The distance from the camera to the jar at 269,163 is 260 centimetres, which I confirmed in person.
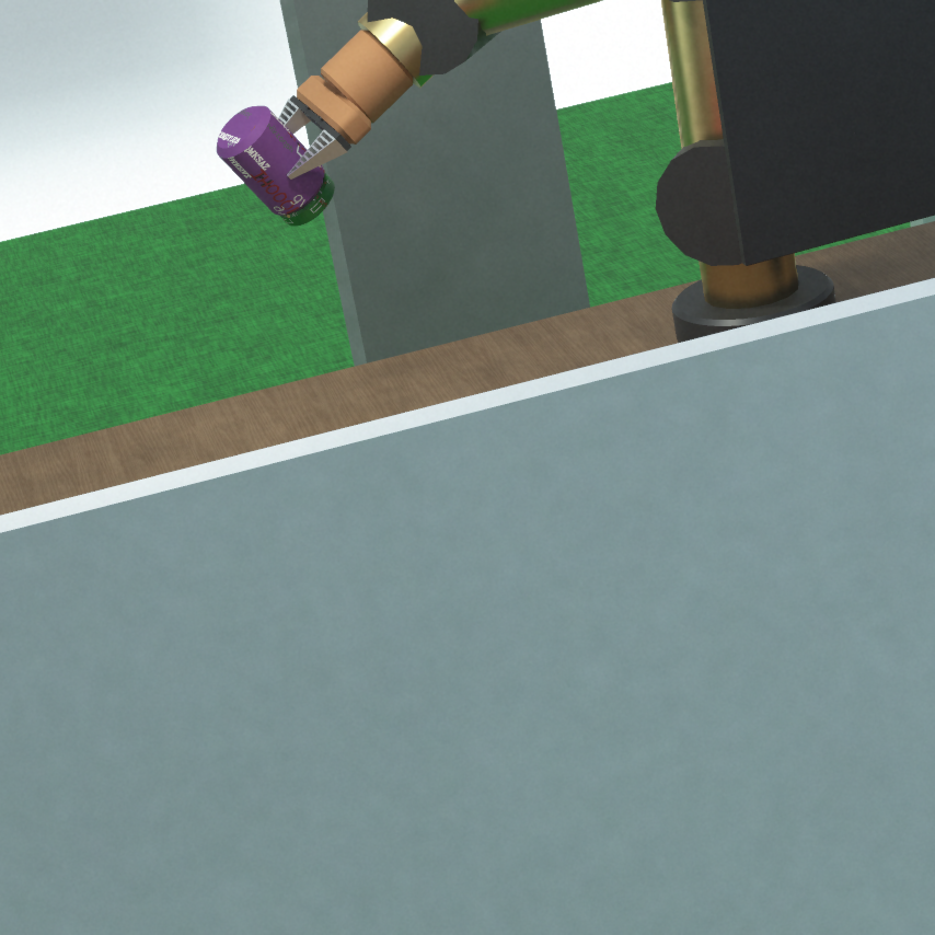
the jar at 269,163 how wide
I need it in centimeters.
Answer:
6 centimetres wide.
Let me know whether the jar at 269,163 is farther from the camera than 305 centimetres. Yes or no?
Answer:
No
